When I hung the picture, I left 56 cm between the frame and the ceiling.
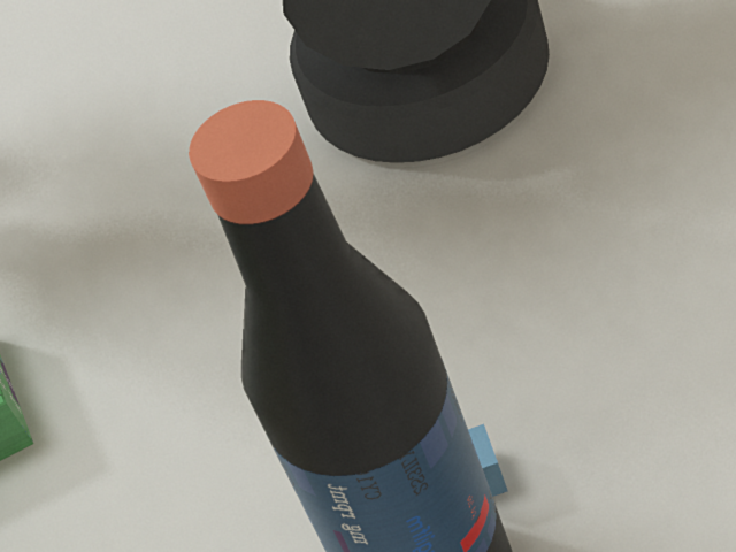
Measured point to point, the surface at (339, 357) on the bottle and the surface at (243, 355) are 3.8 cm apart.
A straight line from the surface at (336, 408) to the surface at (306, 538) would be 16.4 cm long.
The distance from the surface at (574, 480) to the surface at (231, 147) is 24.1 cm.
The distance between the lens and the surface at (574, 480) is 66.1 cm.
